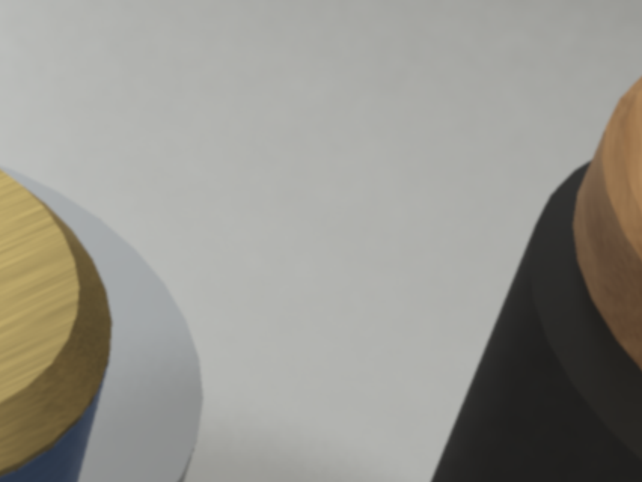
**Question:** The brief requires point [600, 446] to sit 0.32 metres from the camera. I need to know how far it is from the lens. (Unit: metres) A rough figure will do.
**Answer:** 0.27 metres

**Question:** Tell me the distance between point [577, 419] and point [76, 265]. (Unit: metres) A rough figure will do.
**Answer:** 0.08 metres

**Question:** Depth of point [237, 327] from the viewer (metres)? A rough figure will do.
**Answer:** 0.42 metres

